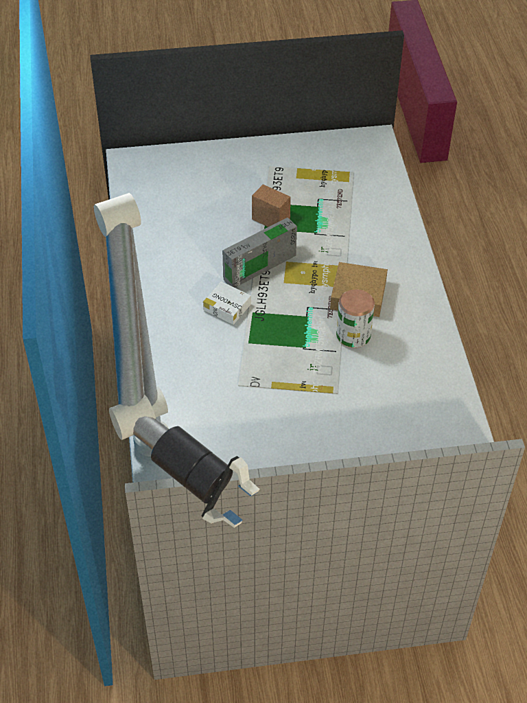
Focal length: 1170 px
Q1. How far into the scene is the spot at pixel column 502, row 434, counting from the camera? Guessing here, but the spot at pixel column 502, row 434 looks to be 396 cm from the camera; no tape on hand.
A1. About 317 cm

